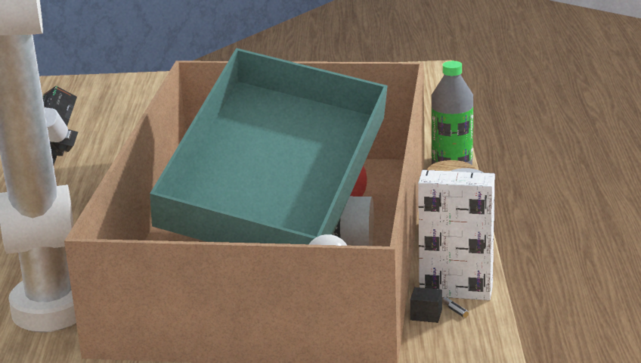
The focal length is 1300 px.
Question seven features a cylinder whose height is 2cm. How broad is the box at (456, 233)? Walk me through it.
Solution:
Depth ≈ 169.5 cm
Opposite edges: (418, 234), (493, 235)
Size in the image = √((493 - 418)² + (235 - 234)²) = 75 px
Physical size = depth · size in the image / focal length = 169.5 · 75 / 1300 = 9.8 cm
